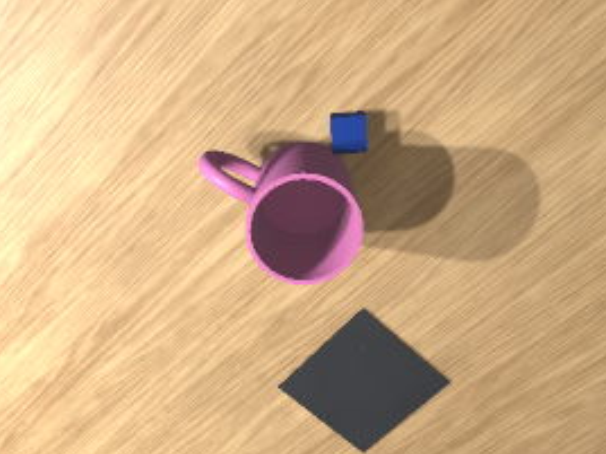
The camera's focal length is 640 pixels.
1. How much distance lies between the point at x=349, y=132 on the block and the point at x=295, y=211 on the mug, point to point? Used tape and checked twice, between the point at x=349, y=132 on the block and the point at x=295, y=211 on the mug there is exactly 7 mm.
It looks closer to 7 centimeters, so I'd double-check that 7 mm.
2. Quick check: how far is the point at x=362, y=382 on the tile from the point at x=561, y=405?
Approximately 15 centimeters
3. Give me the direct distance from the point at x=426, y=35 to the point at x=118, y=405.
Approximately 35 centimeters
